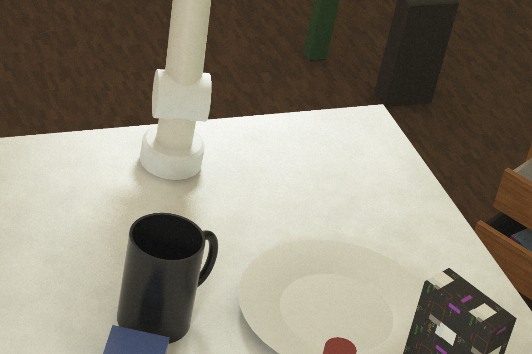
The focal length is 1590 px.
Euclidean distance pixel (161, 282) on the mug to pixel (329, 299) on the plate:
0.2 meters
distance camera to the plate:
1.8 meters
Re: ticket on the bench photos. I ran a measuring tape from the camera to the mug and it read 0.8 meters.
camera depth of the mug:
0.8 meters
